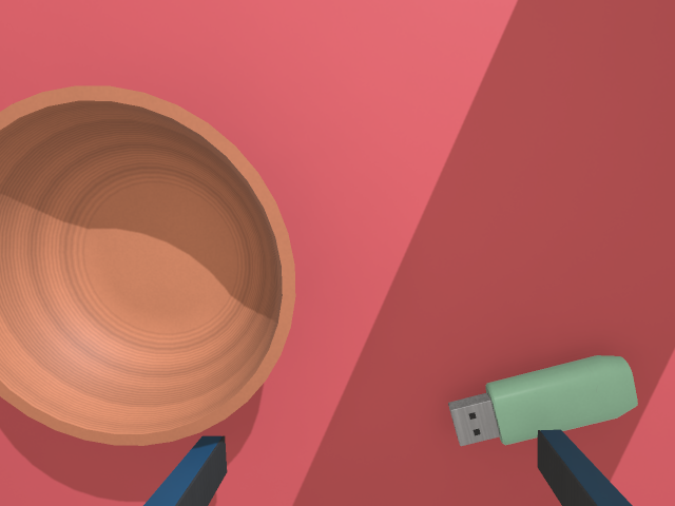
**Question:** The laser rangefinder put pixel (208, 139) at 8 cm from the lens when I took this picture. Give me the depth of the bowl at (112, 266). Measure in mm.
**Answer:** ~107mm

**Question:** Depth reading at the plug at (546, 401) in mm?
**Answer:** ~98mm

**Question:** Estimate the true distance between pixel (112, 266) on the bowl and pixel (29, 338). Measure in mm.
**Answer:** ~23mm

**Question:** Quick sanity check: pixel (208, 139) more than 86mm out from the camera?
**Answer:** nope

